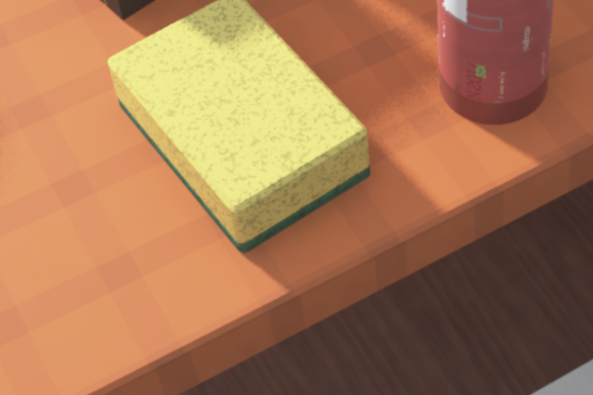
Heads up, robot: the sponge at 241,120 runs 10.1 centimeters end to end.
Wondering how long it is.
I'll go with the given 10.1 centimeters.
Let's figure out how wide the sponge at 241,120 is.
6.9 centimeters wide.
